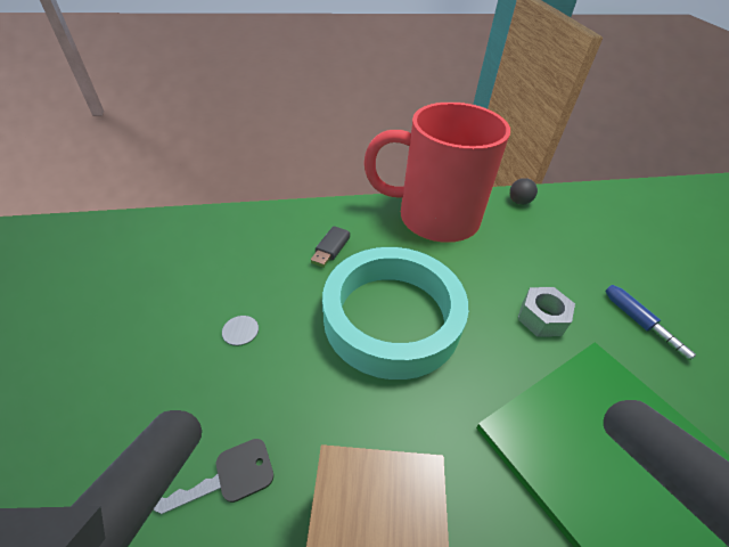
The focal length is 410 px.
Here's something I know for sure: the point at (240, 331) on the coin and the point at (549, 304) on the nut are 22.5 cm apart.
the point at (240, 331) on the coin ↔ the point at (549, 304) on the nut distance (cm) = 22.5
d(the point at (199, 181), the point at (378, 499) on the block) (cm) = 208
